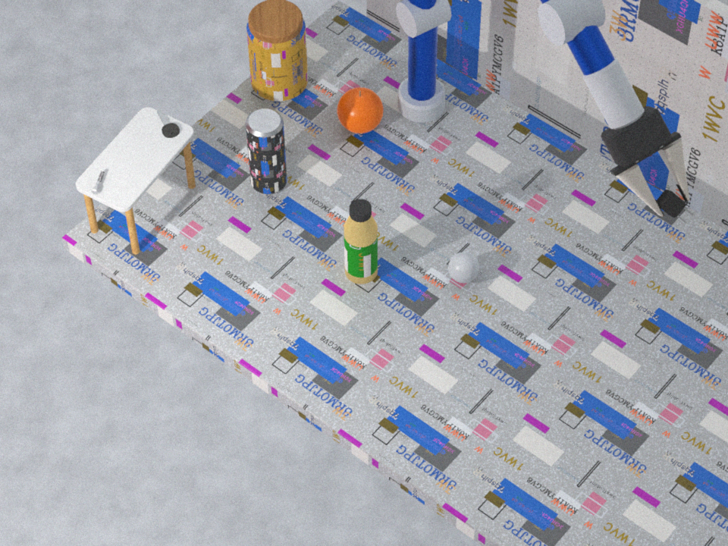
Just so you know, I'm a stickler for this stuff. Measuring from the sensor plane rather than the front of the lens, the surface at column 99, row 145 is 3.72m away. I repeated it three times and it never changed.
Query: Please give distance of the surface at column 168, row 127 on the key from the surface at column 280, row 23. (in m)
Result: Taking depth into account, the surface at column 168, row 127 on the key and the surface at column 280, row 23 are 0.24m apart.
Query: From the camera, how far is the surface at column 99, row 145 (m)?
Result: Along the camera's viewing axis, the surface at column 99, row 145 is 3.72m out.
